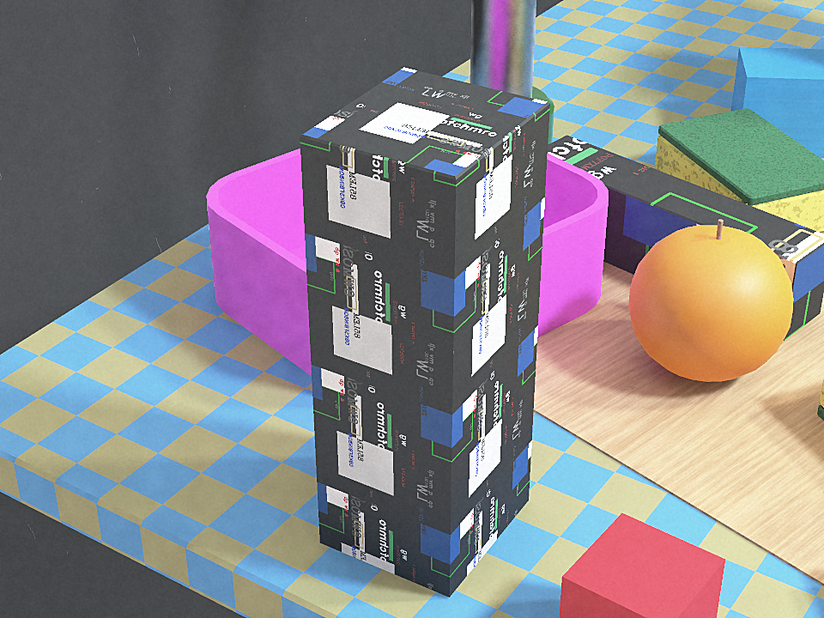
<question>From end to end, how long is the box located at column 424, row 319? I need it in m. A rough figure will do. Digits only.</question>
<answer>0.21</answer>
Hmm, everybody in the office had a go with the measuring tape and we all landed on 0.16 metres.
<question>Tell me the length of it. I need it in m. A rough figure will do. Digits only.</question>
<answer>0.16</answer>
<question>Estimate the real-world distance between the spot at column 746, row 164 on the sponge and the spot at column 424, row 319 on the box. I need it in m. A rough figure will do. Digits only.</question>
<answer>0.29</answer>
